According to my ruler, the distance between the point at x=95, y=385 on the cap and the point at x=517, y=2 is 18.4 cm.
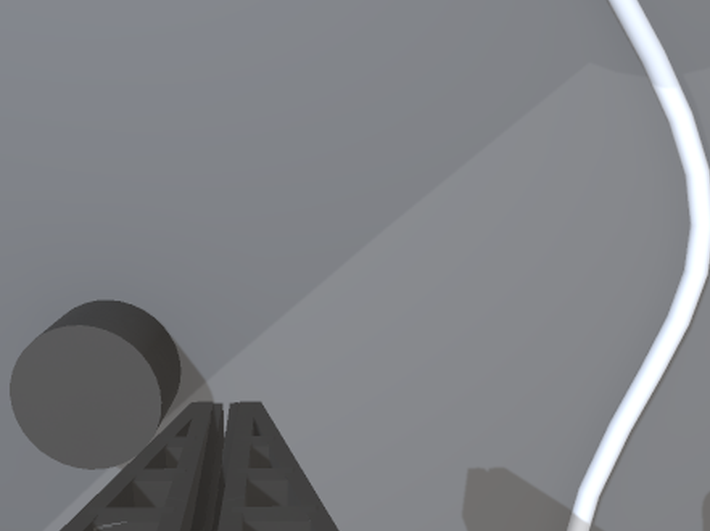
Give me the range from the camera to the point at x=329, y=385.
27.2 cm
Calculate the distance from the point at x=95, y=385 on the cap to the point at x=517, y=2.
18.4 cm
